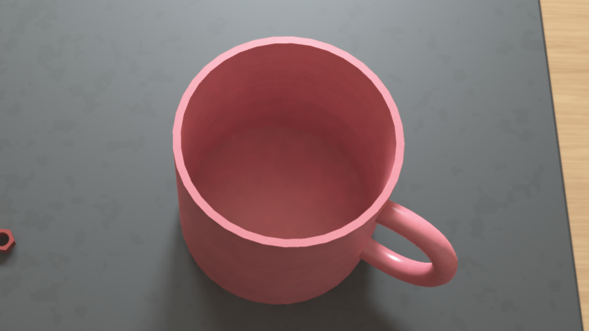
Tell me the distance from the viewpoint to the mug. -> ~17.5 in
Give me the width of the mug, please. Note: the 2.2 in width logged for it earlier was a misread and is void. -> ~3.4 in
